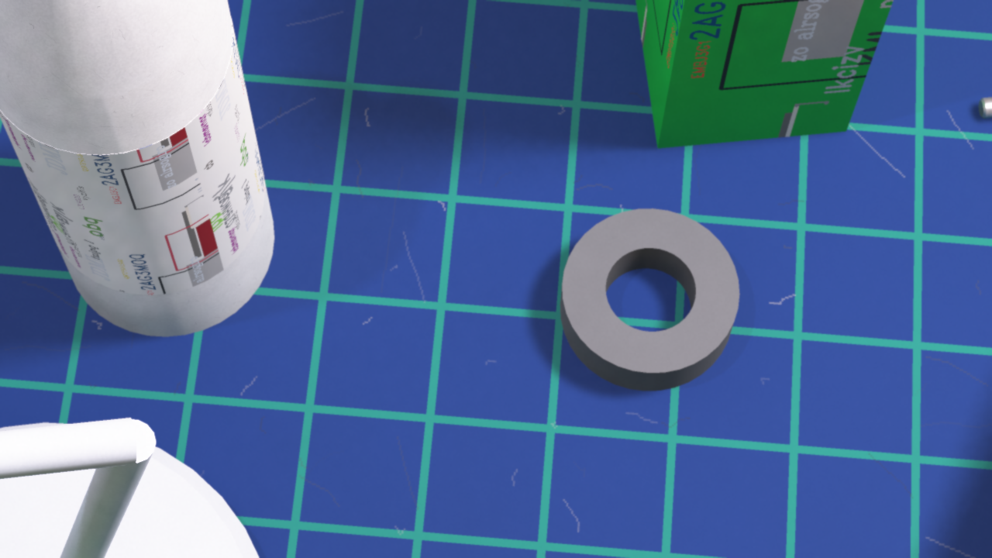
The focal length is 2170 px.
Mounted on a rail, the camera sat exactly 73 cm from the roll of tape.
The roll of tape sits 73 cm from the camera.
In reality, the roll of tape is 5.8 cm wide.
